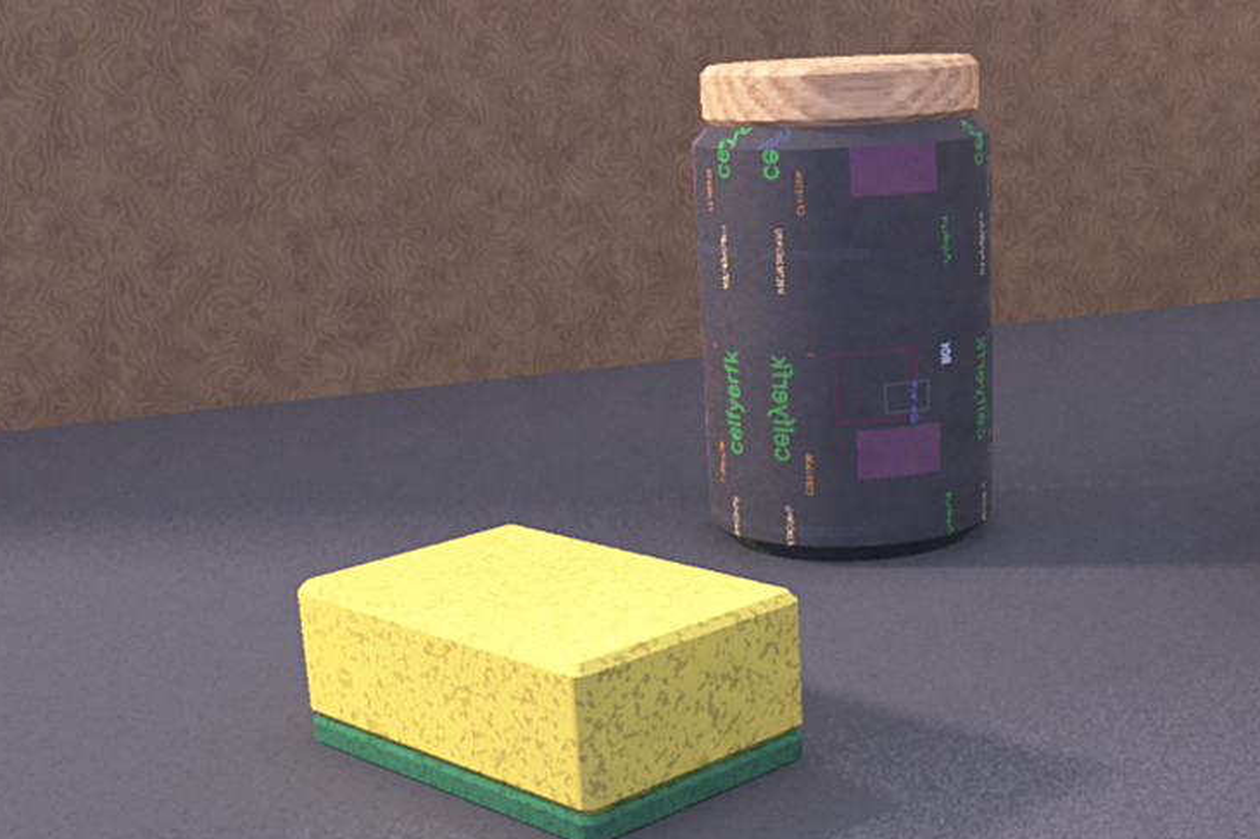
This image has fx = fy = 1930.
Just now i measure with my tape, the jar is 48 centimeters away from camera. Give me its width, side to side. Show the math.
Depth = 48.0 cm (as stated)
Edge pixels: (700, 313), (990, 304)
Size in the image = sqrt((990 - 700)^2 + (313 - 304)^2) = 290 px
Actual size = depth * size in the image / focal length = 48.0 * 290 / 1930 = 7.2 cm
